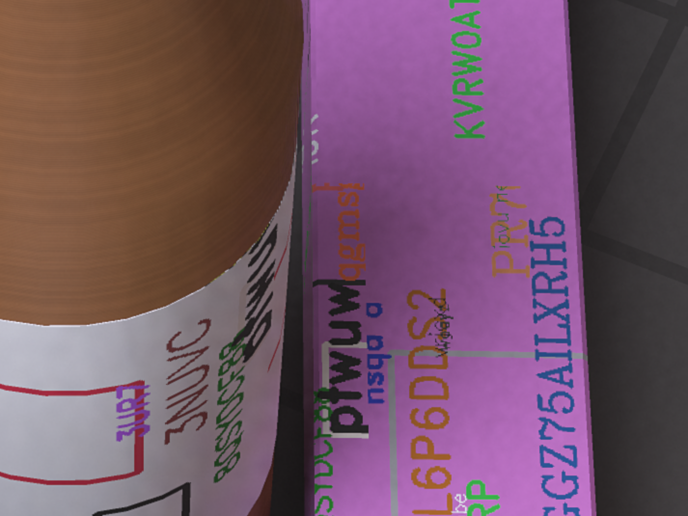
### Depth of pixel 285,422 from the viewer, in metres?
0.578

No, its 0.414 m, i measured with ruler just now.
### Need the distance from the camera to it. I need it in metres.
0.414

